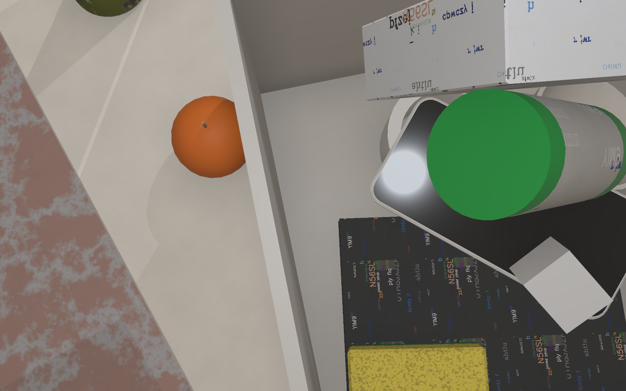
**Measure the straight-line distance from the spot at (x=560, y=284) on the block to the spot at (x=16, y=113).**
1522 millimetres

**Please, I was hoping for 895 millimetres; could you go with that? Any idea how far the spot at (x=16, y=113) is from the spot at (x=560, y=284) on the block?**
1522 millimetres

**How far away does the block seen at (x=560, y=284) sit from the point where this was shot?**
271 millimetres

